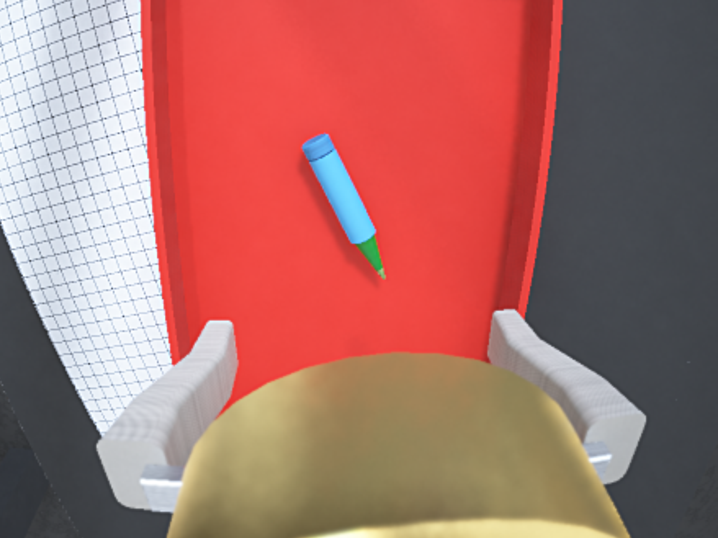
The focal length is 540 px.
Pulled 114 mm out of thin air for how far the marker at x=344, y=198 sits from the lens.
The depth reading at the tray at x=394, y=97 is 275 mm.
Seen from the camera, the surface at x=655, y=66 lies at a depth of 280 mm.
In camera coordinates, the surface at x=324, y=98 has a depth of 272 mm.
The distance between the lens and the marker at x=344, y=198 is 280 mm.
